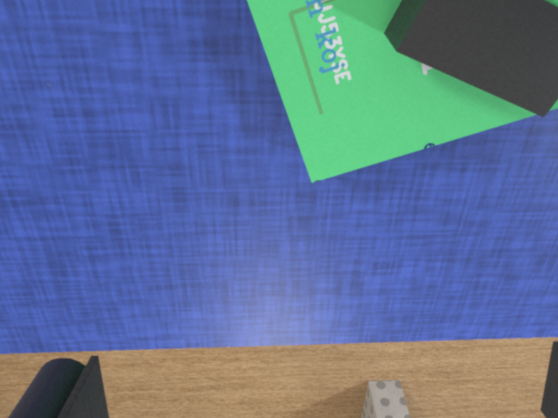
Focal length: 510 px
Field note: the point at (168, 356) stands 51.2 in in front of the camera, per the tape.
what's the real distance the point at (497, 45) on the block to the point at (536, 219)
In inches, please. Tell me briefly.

Straight line: 5.7 in.

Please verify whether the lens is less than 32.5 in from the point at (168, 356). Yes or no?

no

